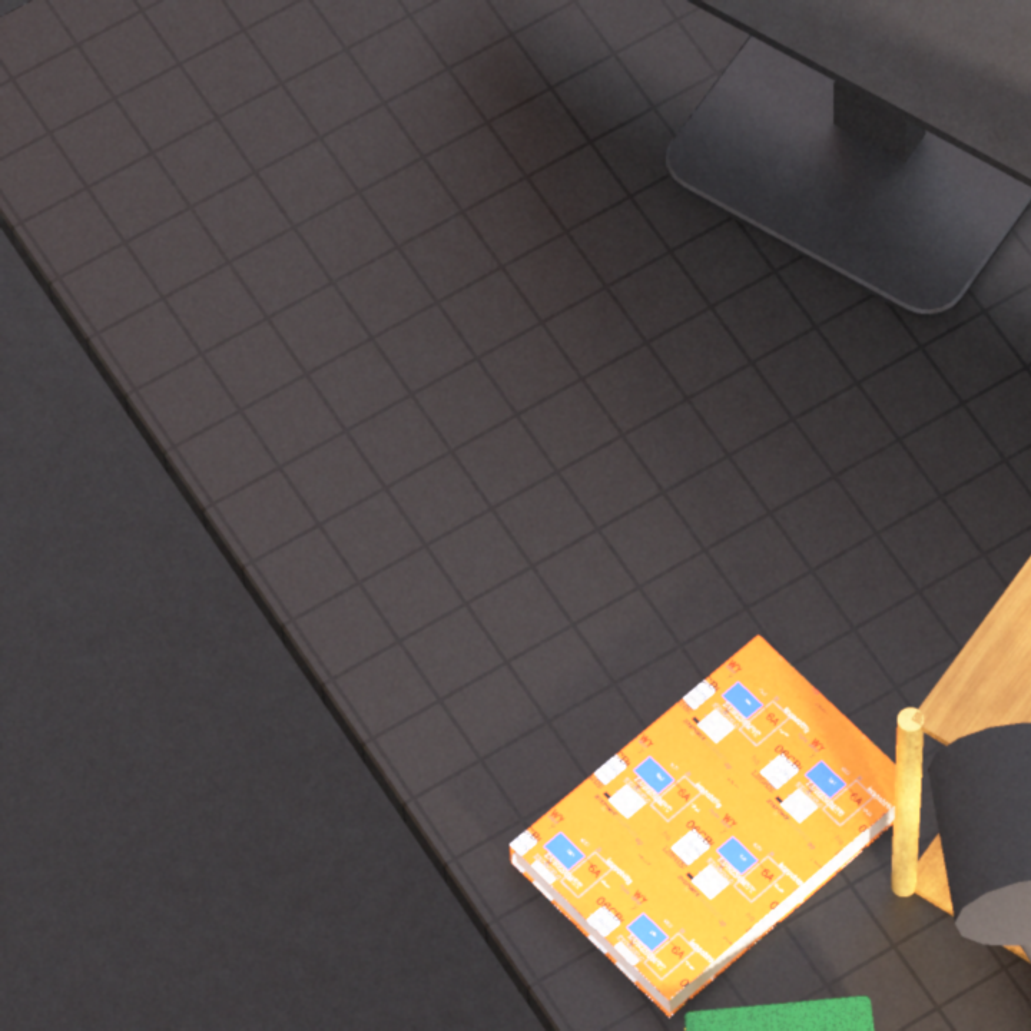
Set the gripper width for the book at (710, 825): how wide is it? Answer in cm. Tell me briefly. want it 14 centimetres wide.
Around 15 centimetres, I'd say.

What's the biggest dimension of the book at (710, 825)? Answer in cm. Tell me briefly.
My estimate is 21 centimetres.

